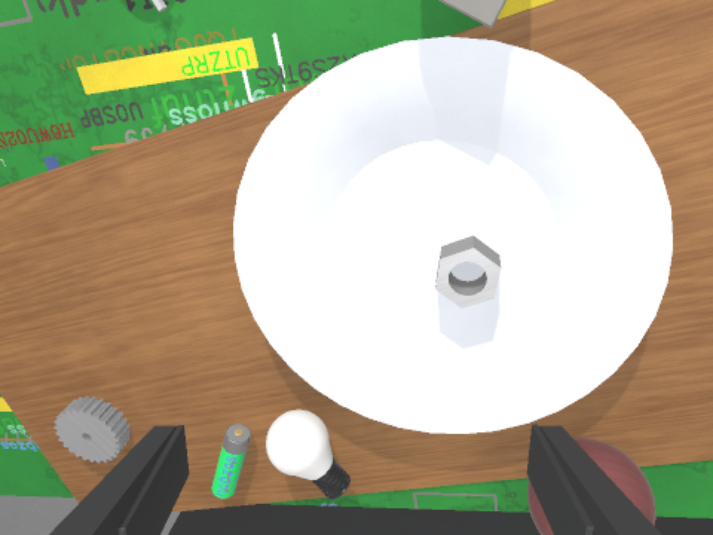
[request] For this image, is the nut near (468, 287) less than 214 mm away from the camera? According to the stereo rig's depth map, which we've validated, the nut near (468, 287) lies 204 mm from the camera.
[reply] yes
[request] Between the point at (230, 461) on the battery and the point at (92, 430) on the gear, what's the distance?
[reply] about 75 mm
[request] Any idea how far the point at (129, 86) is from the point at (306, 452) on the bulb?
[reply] about 166 mm
